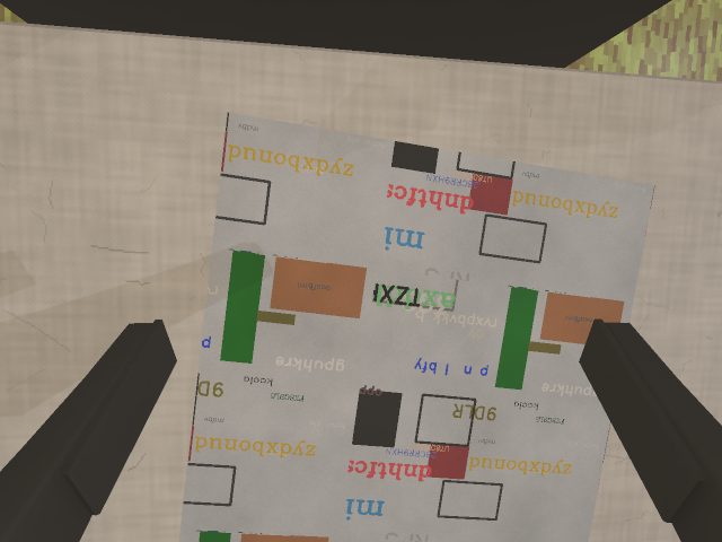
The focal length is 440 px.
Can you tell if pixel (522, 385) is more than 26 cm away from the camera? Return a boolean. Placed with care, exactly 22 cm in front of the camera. false
